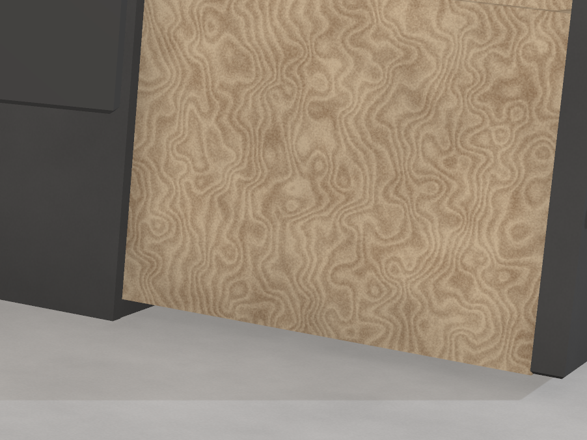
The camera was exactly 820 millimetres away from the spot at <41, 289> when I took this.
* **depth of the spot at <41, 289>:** 820 millimetres
